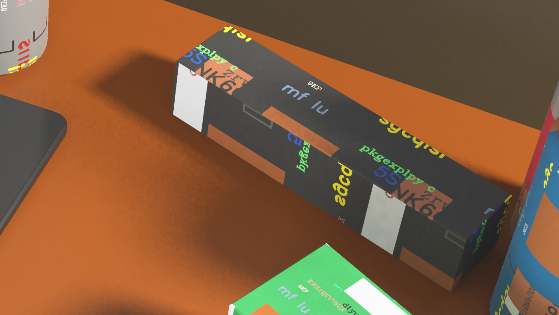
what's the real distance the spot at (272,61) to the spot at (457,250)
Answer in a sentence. Taking depth into account, the spot at (272,61) and the spot at (457,250) are 159 mm apart.
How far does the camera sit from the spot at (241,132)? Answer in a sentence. The z-distance from the camera to the spot at (241,132) is 839 mm.
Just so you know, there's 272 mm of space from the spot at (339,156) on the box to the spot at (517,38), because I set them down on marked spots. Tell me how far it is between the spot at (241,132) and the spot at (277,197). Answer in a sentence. A straight line from the spot at (241,132) to the spot at (277,197) would be 42 mm long.
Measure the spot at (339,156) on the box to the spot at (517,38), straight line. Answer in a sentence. Taking depth into account, the spot at (339,156) on the box and the spot at (517,38) are 272 mm apart.
